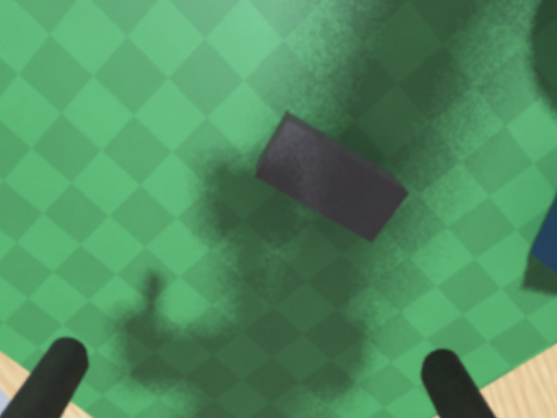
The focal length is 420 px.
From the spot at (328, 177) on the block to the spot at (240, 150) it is 5 cm.
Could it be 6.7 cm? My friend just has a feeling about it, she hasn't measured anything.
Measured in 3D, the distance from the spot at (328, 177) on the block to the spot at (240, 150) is 5 cm.
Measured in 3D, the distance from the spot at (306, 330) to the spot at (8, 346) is 18.2 cm.
